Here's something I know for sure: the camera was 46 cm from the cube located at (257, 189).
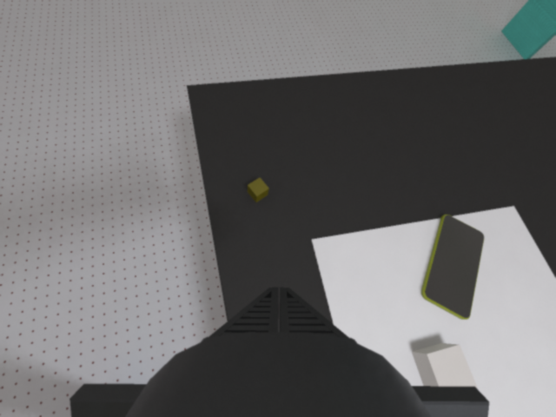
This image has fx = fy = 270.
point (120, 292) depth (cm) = 115
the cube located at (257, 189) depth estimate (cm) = 46
